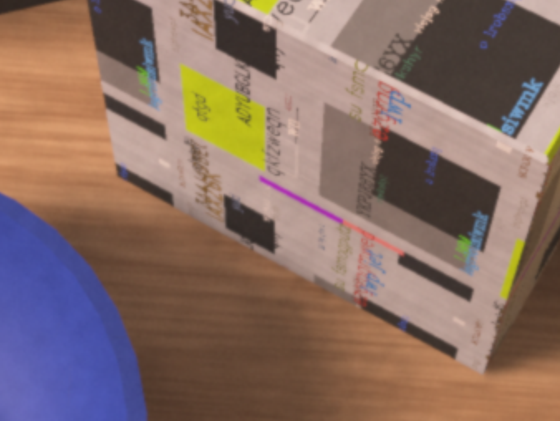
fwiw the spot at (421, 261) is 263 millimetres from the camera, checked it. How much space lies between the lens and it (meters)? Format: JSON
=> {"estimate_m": 0.263}
